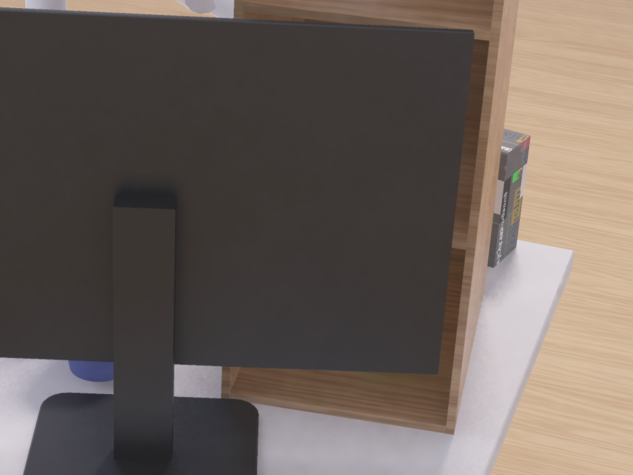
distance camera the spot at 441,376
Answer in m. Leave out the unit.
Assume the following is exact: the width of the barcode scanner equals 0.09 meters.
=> 1.67
